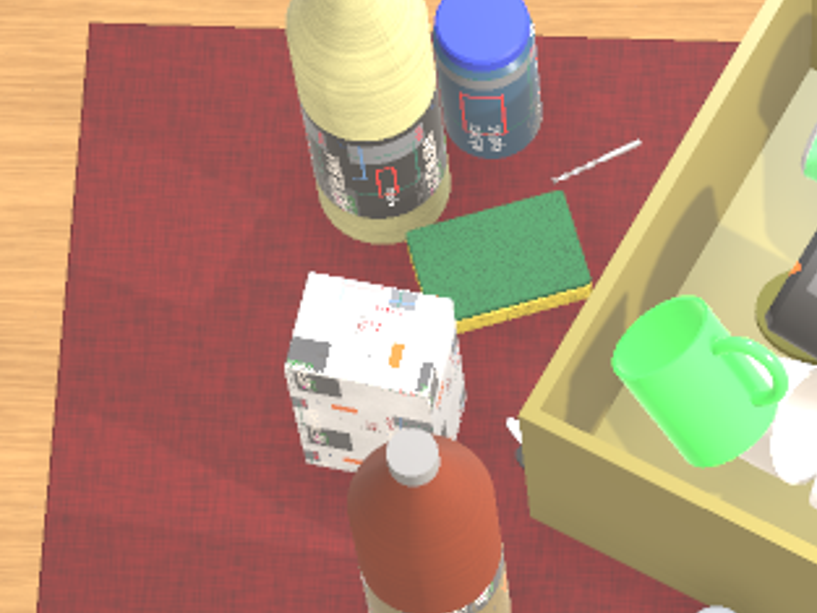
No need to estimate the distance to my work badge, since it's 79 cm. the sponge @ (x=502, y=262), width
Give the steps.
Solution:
Distance from the camera ≈ 307.3 cm
Edges: (484, 212), (513, 315)
Apparent size = √((513 − 484)² + (315 − 212)²) = 107 px
Focal length ≈ 4690 px
Physical size = distance from the camera × apparent size ÷ focal length = 307.3 × 107 ÷ 4690 = 7.0 cm
